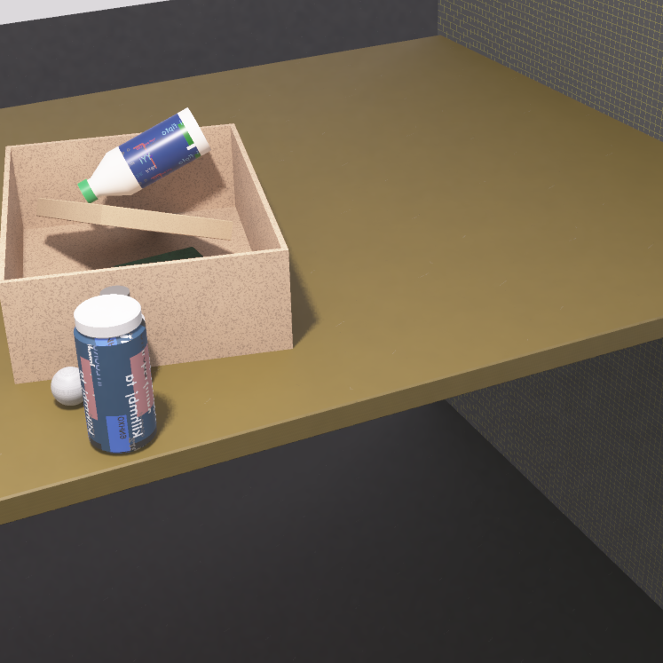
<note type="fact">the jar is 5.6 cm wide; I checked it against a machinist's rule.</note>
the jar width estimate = 5.6 cm
